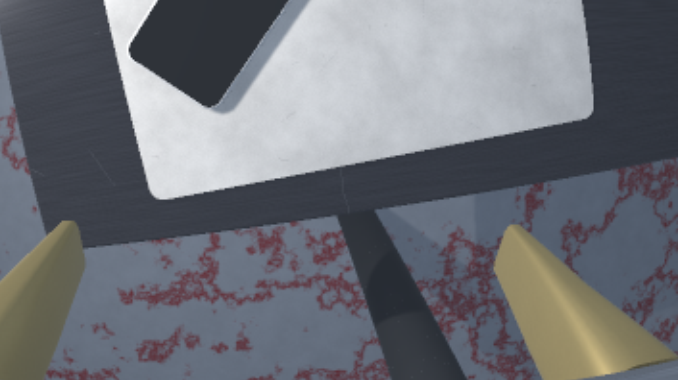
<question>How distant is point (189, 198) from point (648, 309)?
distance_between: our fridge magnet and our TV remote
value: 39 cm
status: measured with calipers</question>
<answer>181.1 cm</answer>
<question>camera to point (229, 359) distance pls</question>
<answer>147.7 cm</answer>
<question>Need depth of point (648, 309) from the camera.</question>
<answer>163.3 cm</answer>
